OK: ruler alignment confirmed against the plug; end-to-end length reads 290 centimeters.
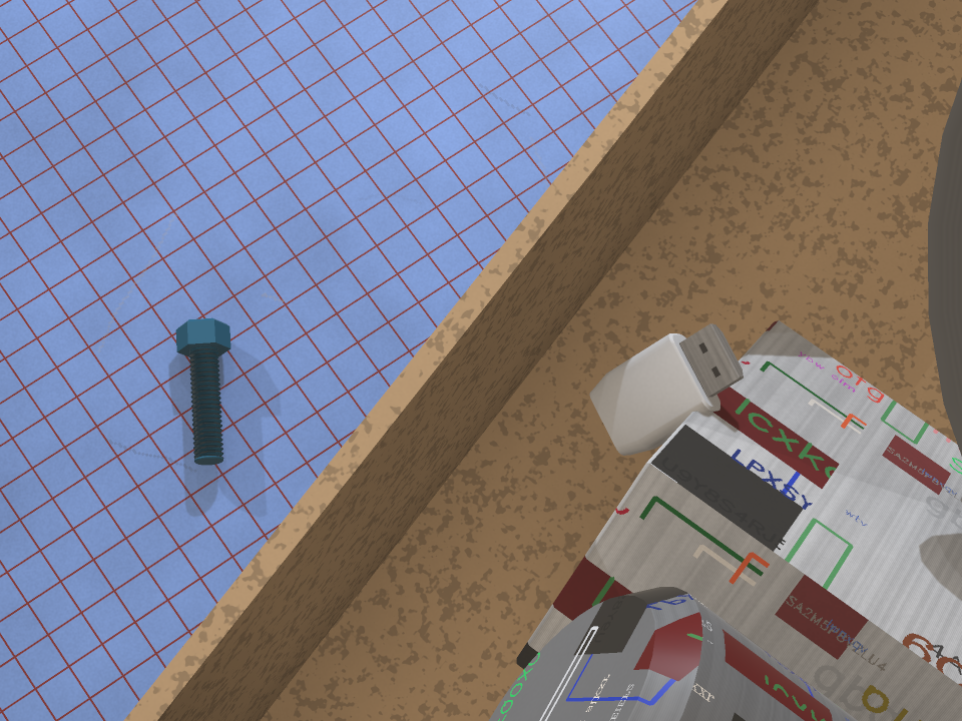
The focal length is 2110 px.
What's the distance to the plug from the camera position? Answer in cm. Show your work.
290 centimeters can't be right, so I'll go by the picture.
True size ≈ 3.4 cm
Endpoints: (605, 426), (731, 349)
Apparent size = √((731 − 605)² + (426 − 349)²) = 148 px
Depth = focal length × true size / apparent size = 2110 × 3.4 / 148 = 48.5 cm
